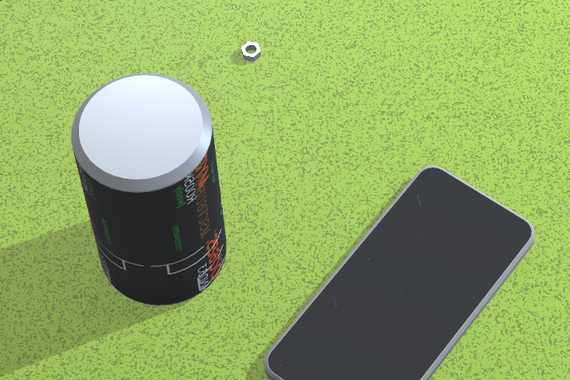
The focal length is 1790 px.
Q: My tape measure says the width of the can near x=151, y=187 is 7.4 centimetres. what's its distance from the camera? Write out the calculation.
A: Actual size ≈ 7.4 cm (your figure)
Opposite edges: (86, 205), (217, 173)
Size in pixels = √((217 - 86)² + (205 - 173)²) = 135 px
Depth = focal length · actual size / size in pixels = 1790 · 7.4 / 135 = 98.1 cm
